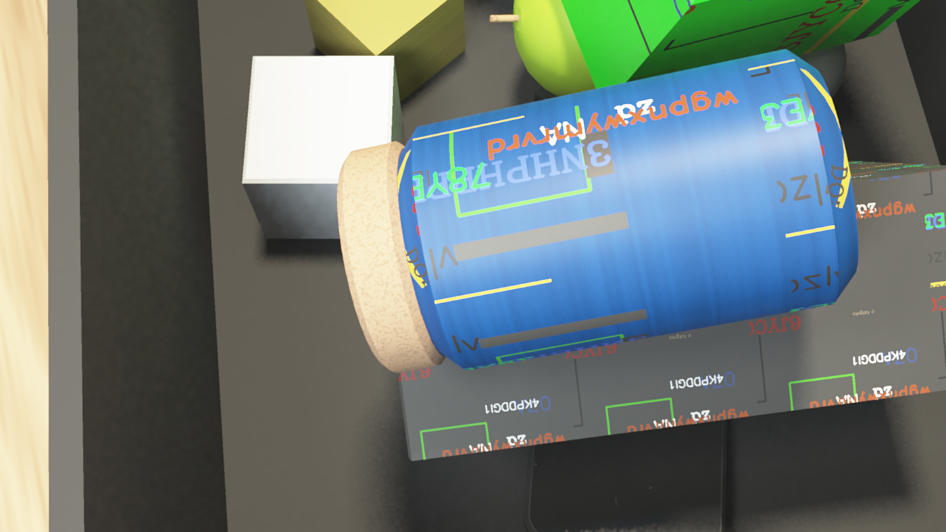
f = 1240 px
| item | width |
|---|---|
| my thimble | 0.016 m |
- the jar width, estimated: 0.061 m.
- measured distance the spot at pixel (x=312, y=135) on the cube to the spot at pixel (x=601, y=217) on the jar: 0.18 m.
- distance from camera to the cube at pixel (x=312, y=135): 0.434 m.
